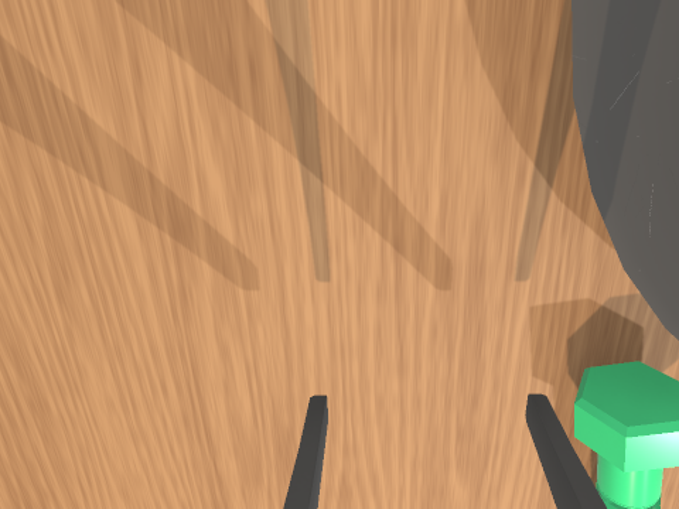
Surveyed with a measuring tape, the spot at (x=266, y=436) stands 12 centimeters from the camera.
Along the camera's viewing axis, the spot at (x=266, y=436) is 12 centimeters out.
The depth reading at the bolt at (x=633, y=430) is 8.7 centimeters.
